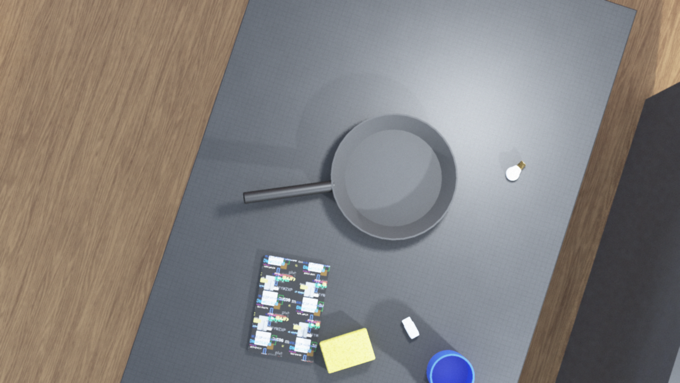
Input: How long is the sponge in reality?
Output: About 9 centimeters, I think.
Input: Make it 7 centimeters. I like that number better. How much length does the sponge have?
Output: close to 9 centimeters
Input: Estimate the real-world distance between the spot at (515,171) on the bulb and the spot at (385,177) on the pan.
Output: About 25 centimeters, straight-line.
